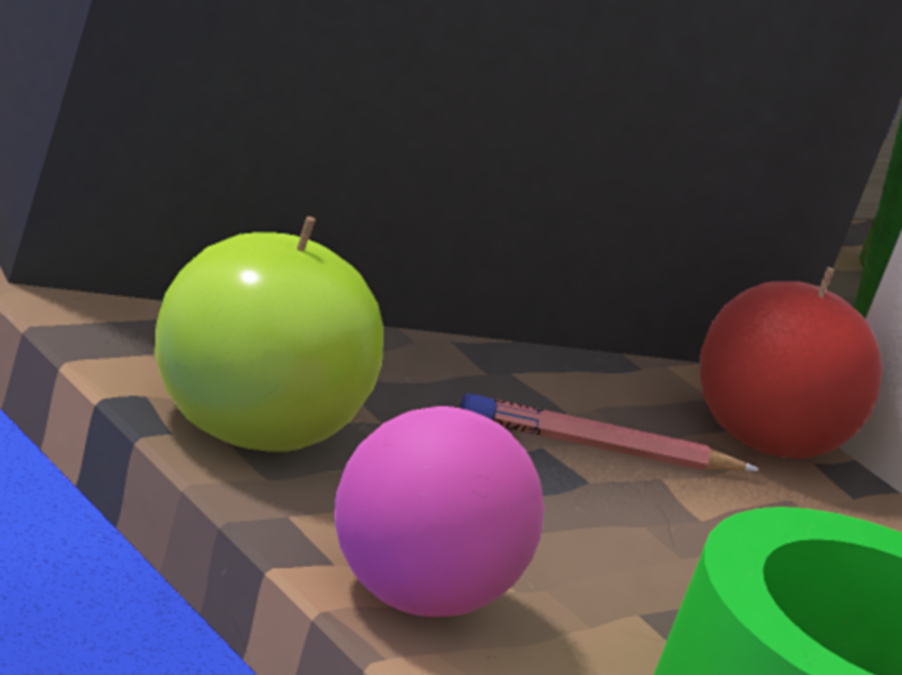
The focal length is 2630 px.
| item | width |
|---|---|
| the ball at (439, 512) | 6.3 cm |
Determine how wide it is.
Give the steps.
True size ≈ 6.3 cm (from the question)
So the width is 6.3 cm.
